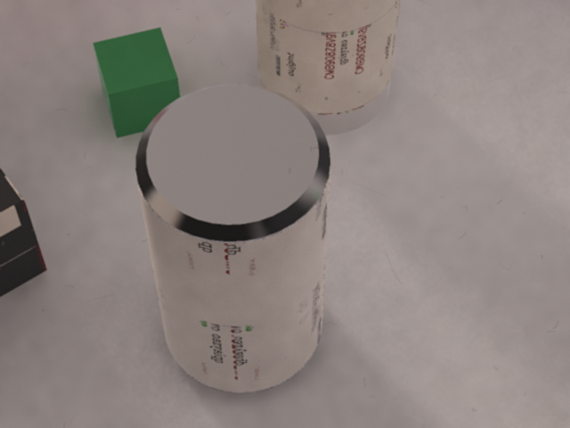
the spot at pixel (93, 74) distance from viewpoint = 58 cm
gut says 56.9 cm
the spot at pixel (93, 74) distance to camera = 58 cm
